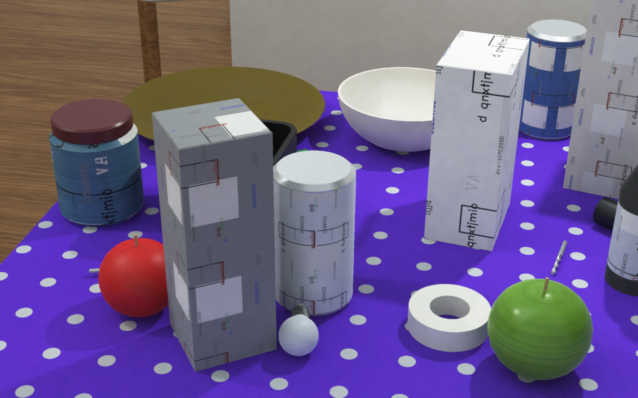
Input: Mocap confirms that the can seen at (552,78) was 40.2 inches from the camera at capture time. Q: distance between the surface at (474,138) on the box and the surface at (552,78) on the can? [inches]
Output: 10.1
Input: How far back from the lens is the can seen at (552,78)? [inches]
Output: 40.2
